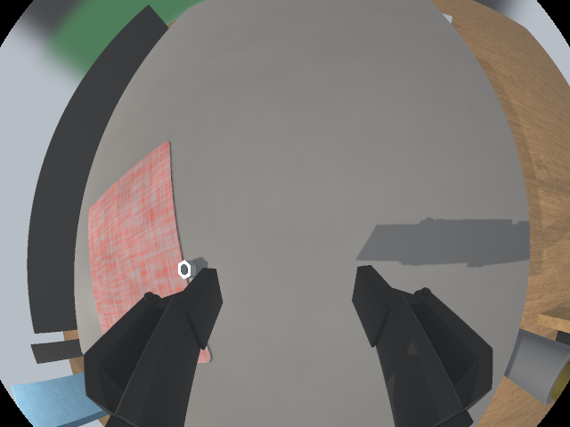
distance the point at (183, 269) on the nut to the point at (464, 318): 26.1cm
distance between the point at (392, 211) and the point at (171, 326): 15.8cm
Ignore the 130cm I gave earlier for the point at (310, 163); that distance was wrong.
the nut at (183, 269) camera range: 17.8cm
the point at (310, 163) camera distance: 17.1cm
